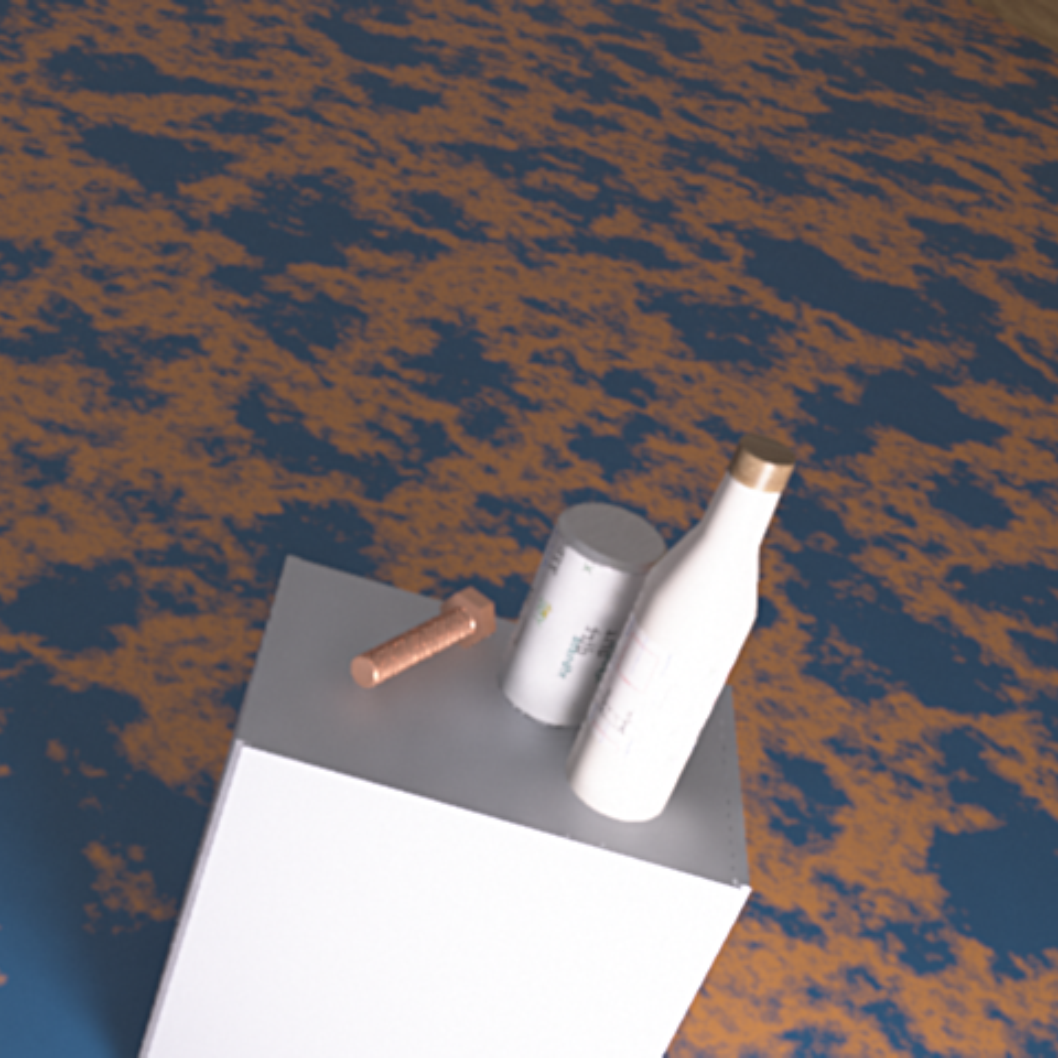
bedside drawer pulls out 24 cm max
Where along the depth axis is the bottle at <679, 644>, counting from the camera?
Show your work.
True span ≈ 5.7 cm
Edges: (638, 601), (737, 649)
Span in pixels = √((737 − 638)² + (649 − 601)²) = 110 px
Focal length ≈ 1850 px
Depth = focal length × true span ÷ span in pixels = 1850 × 5.7 ÷ 110 = 95.9 cm
